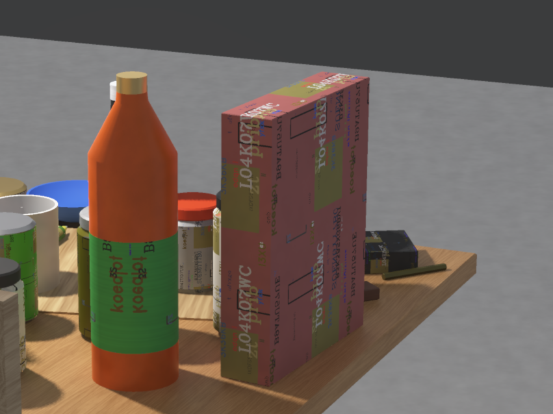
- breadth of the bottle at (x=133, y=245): 0.09 meters
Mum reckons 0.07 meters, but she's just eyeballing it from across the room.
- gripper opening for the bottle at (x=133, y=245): 0.09 meters
